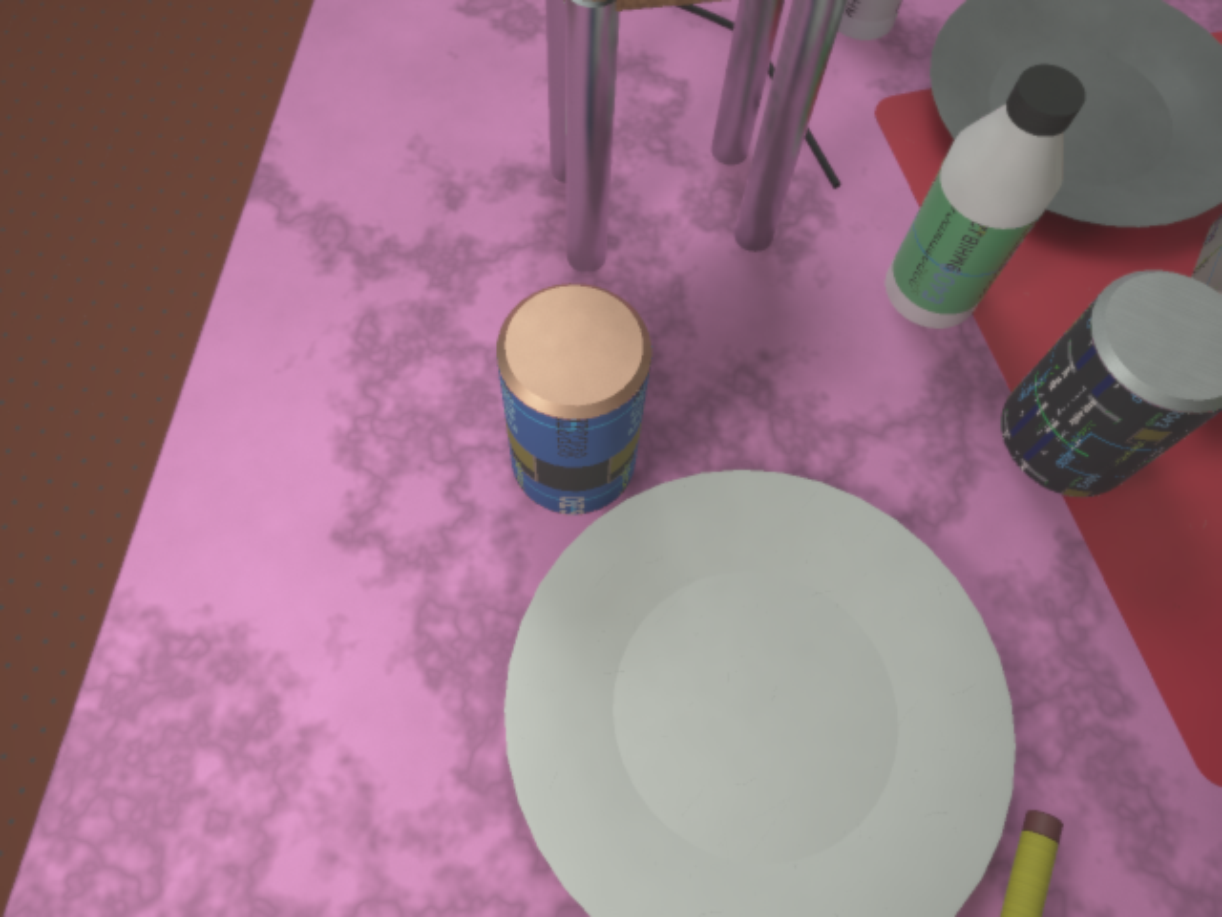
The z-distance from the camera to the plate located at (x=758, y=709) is 467 mm.
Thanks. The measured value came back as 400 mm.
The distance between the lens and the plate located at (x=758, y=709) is 400 mm.
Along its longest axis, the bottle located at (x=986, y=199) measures 135 mm.
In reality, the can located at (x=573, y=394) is 51 mm wide.
